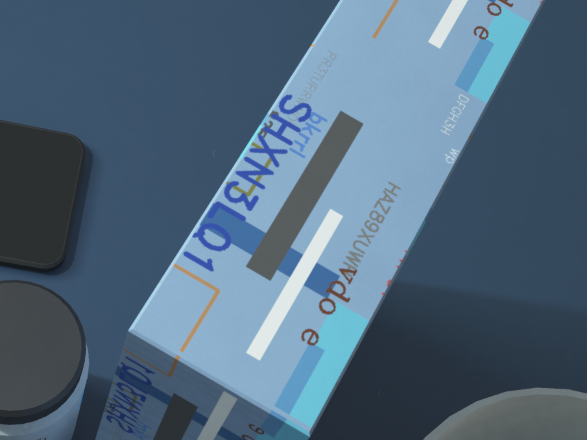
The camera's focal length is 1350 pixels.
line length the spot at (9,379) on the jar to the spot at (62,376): 2.1 cm
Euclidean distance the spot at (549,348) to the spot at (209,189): 19.8 cm
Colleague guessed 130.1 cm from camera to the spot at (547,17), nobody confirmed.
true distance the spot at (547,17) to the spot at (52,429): 40.5 cm
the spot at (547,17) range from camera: 80.2 cm
